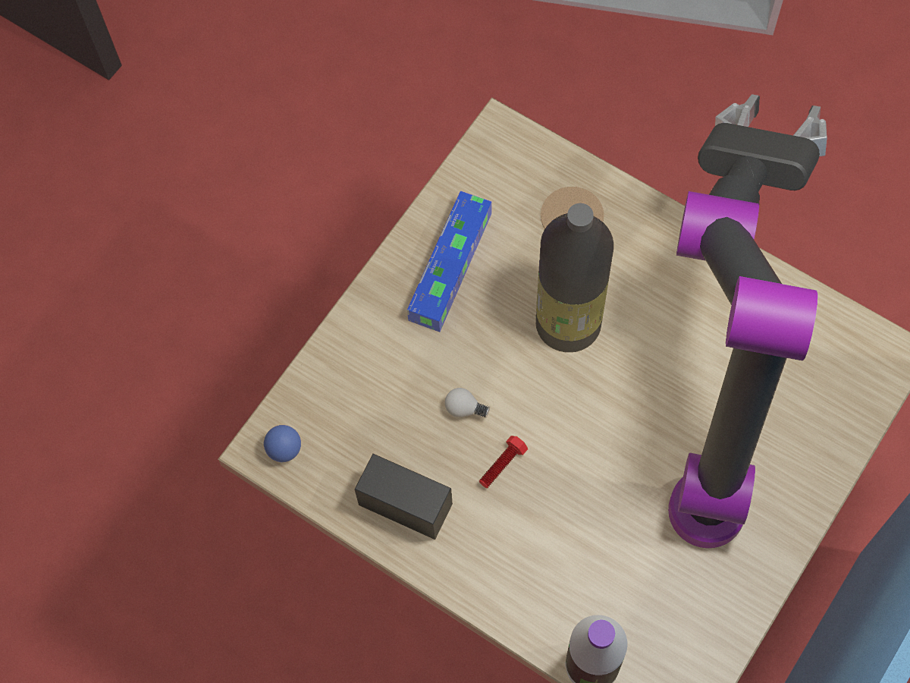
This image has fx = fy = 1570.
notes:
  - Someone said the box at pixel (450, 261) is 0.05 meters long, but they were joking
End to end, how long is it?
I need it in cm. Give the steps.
Depth ≈ 210.0 cm
Endpoints: (421, 324), (477, 196)
Size in pixels = √((477 - 421)² + (324 - 196)²) = 140 px
Real size = depth · size in pixels / focal length = 210.0 · 140 / 1570 = 18.7 cm
